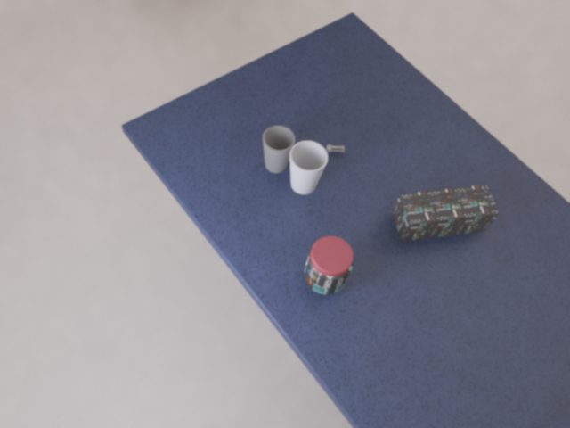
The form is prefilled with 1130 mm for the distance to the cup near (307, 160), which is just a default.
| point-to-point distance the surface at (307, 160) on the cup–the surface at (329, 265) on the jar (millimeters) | 278 |
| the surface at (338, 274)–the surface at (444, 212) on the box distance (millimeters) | 274 |
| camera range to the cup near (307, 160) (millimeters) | 1219 |
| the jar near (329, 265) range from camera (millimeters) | 1038 |
